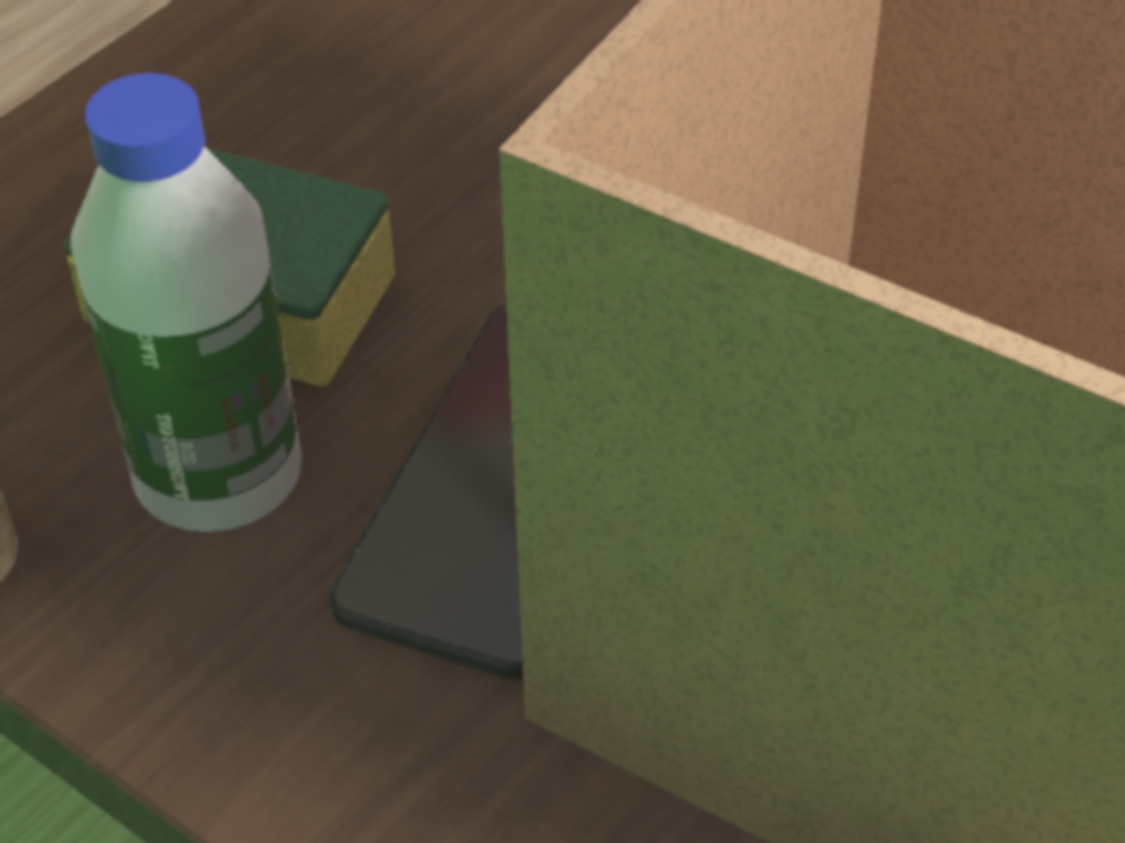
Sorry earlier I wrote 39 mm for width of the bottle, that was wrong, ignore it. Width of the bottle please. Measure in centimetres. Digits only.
5.3
